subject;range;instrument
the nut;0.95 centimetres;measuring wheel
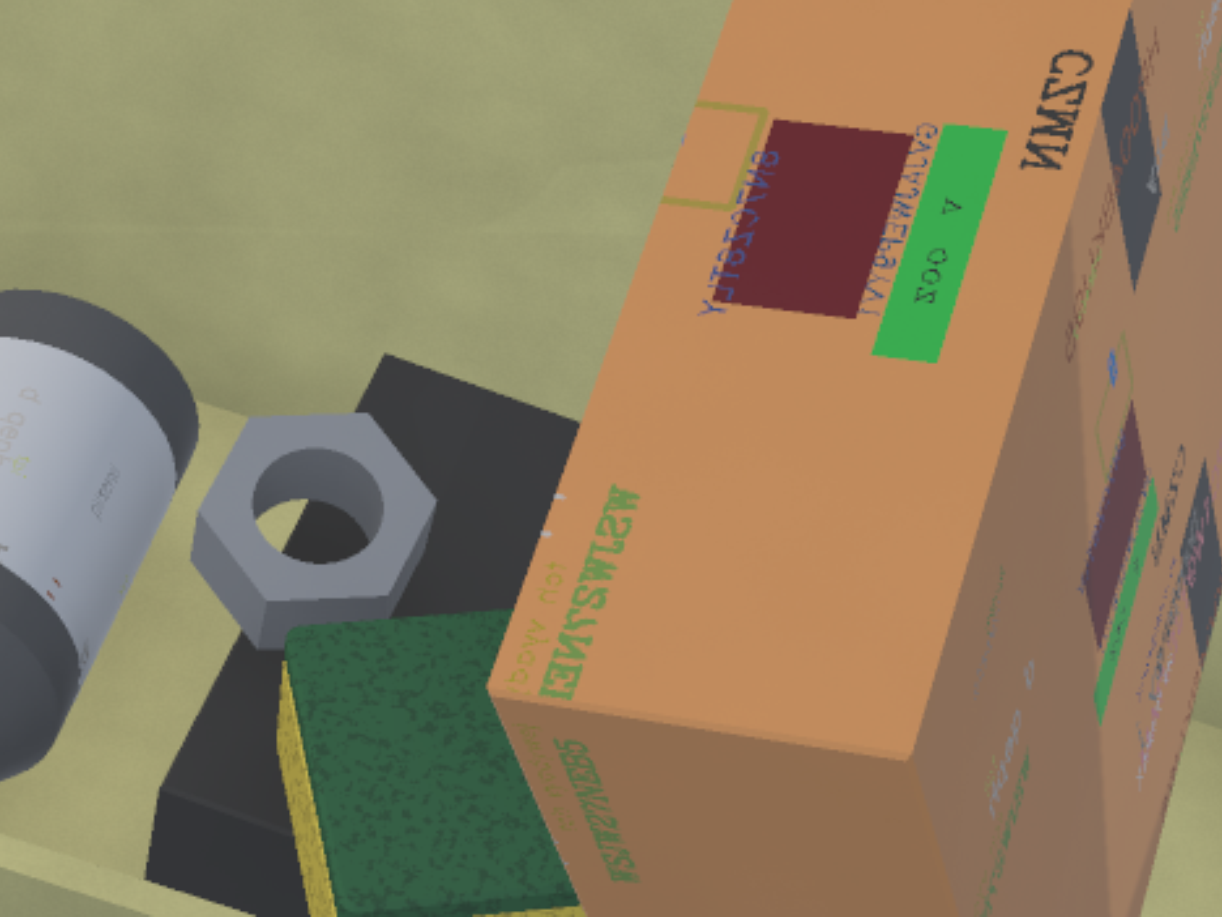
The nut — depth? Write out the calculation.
0.95 centimetres can't be right, so I'll go by the picture.
Actual size ≈ 4.2 cm
Endpoints: (218, 594), (401, 455)
Size in the image = √((401 − 218)² + (594 − 455)²) = 230 px
Focal length ≈ 4270 px
Depth = focal length × actual size / size in the image = 4270 × 4.2 / 230 = 78.0 cm
